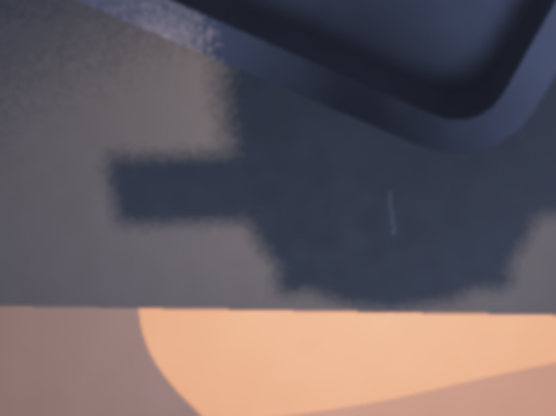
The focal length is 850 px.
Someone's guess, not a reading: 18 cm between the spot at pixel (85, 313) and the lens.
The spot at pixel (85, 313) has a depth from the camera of 16.1 cm.
